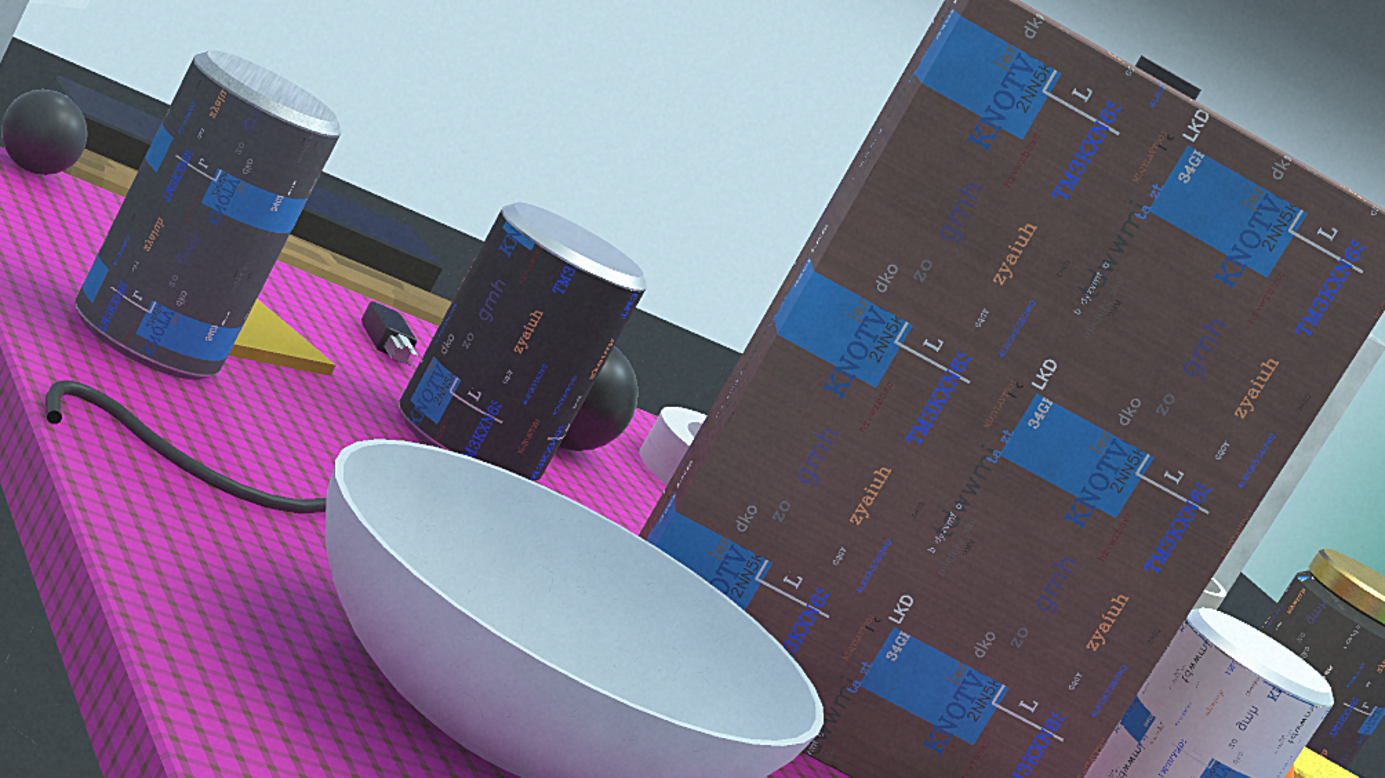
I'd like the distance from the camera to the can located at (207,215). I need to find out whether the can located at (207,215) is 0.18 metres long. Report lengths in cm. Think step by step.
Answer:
Real size ≈ 13.0 cm
Edges: (134, 360), (277, 74)
Size in the image = √((277 − 134)² + (360 − 74)²) = 320 px
Focal length ≈ 2650 px
Distance = focal length × real size ÷ size in the image = 2650 × 13.0 ÷ 320 = 107.7 cm
